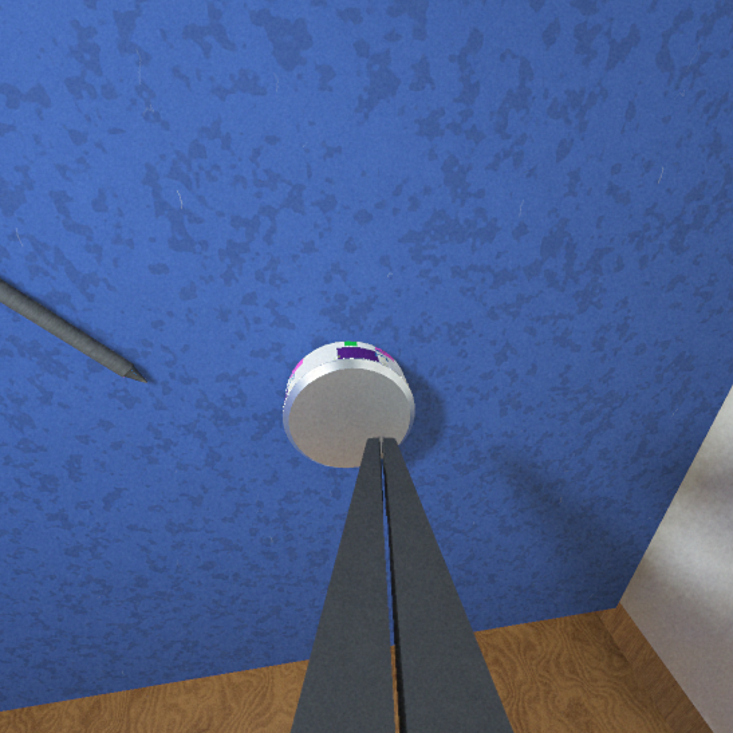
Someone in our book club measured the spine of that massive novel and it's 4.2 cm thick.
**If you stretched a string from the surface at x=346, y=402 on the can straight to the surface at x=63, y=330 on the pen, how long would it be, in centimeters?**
16.6 cm

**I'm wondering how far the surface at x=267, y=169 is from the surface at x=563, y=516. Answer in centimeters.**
39.3 cm

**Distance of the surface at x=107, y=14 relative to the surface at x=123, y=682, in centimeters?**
58.5 cm

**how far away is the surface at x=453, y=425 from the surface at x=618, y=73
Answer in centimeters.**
23 cm

